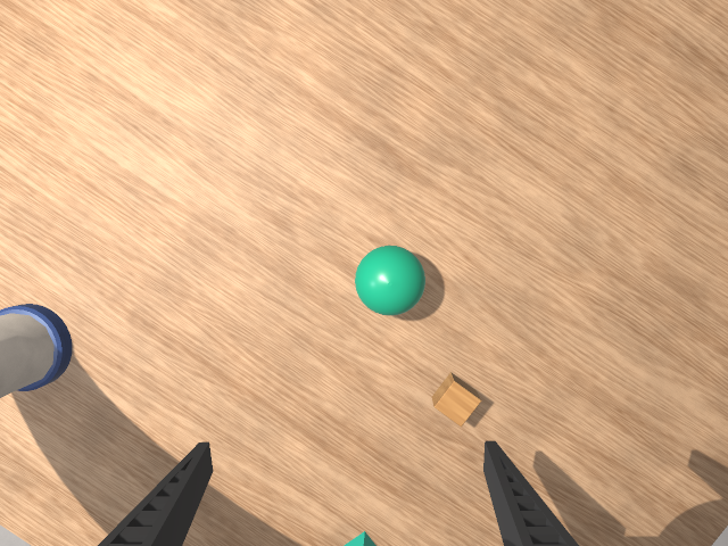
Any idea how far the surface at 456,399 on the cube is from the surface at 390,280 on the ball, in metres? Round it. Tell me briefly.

That's roughly 0.14 meters.

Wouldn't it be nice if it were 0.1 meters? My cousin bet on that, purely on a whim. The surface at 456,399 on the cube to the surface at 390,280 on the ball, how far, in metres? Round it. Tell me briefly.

Roughly 0.14 meters.

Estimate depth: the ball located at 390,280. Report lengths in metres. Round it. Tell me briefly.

0.45 meters, roughly.

